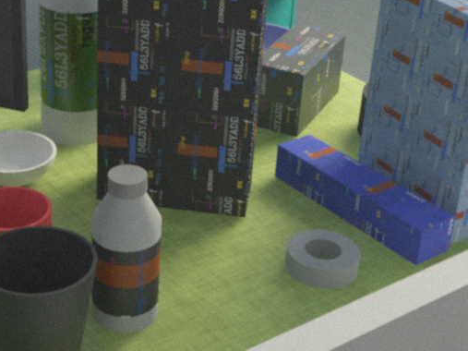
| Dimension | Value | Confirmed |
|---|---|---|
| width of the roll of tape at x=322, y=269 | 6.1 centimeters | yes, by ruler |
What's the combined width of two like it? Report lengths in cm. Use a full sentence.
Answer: Going by the figure you gave, it's 12.2 cm.
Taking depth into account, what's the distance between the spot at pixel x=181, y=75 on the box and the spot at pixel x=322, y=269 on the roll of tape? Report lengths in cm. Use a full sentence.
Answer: In the real scene, the spot at pixel x=181, y=75 on the box and the spot at pixel x=322, y=269 on the roll of tape are separated by 21 cm, point to point.
